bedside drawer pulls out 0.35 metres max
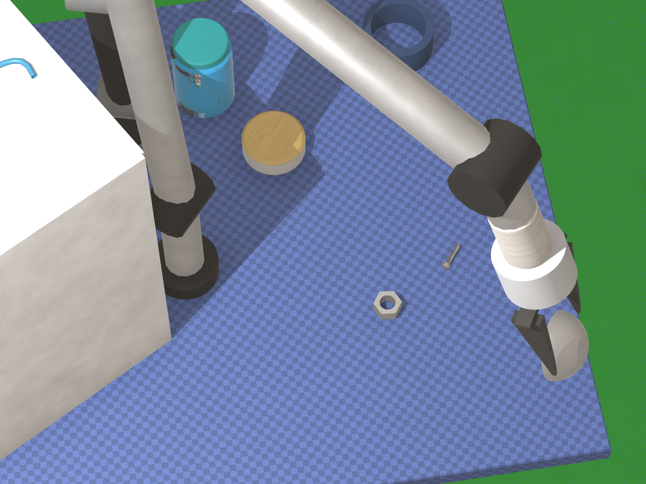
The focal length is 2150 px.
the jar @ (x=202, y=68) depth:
2.81 metres.
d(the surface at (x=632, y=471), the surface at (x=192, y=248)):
1.06 metres.
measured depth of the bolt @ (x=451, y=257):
2.81 metres.
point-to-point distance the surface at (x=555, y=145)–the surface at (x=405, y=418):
1.13 metres.
